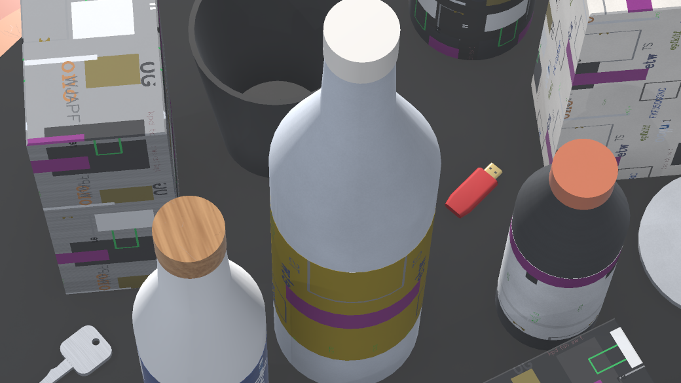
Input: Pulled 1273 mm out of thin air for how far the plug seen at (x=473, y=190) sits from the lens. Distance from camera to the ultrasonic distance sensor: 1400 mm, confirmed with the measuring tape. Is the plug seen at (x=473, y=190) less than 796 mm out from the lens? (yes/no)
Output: No.
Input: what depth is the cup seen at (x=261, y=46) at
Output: 1094 mm.
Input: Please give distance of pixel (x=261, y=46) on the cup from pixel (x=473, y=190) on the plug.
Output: 137 mm.
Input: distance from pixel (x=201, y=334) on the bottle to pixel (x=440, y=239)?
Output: 235 mm.
